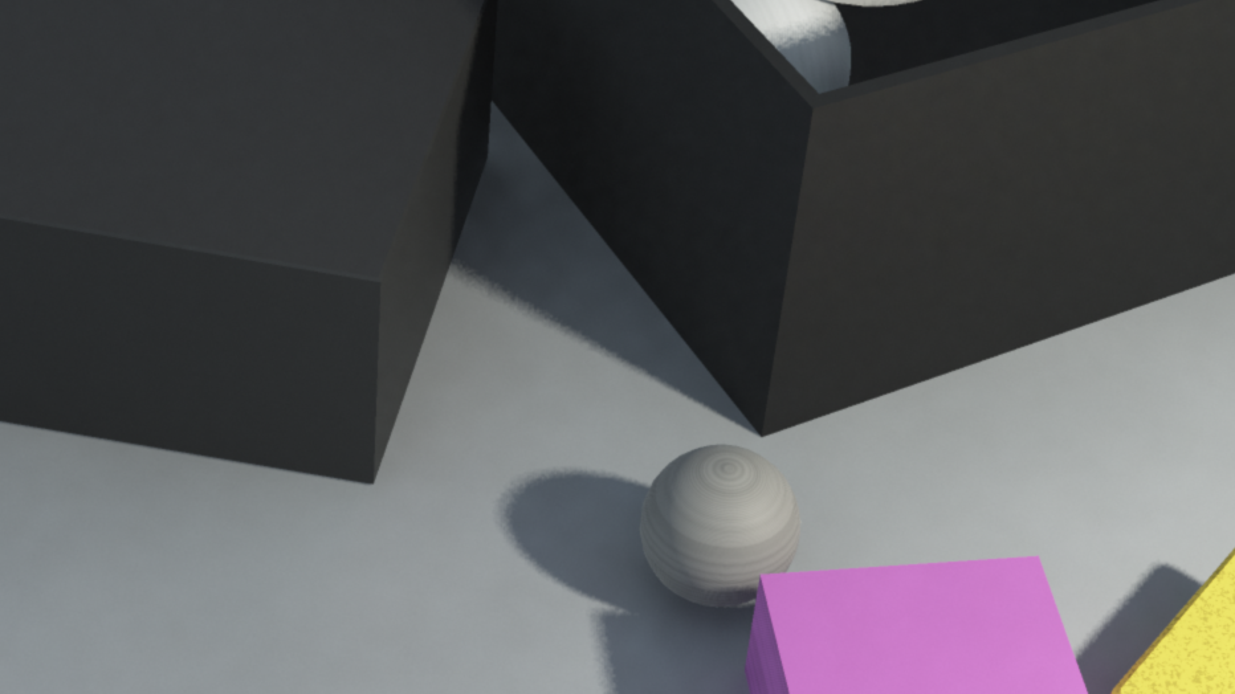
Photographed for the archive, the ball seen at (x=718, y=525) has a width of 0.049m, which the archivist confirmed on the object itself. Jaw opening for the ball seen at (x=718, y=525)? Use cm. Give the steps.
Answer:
Actual span = 4.9 cm (as stated)
No estimate is needed, so the answer is 4.9 cm.
